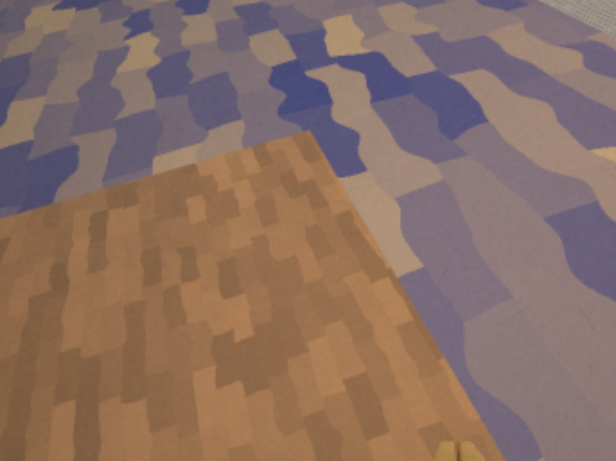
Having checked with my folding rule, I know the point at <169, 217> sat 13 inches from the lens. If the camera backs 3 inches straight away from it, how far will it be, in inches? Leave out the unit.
16
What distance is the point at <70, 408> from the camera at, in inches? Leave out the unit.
9.3
